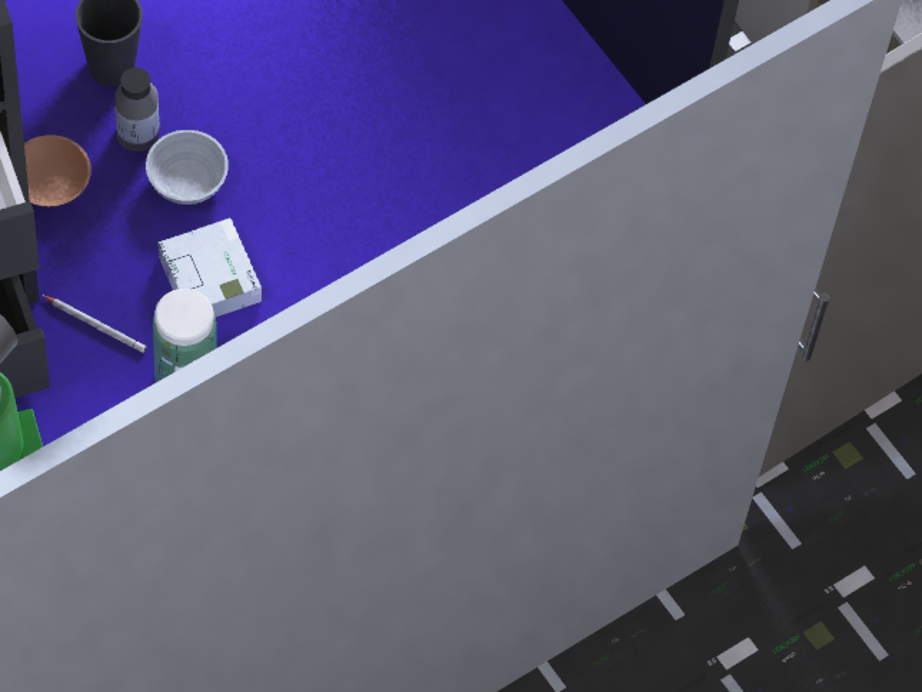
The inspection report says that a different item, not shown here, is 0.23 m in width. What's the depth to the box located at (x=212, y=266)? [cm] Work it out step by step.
True size ≈ 8.2 cm
Edge pixels: (172, 288), (247, 255)
Size in pixels = √((247 - 172)² + (288 - 255)²) = 82 px
Focal length ≈ 3640 px
Depth = focal length × true size / size in pixels = 3640 × 8.2 / 82 = 364.0 cm
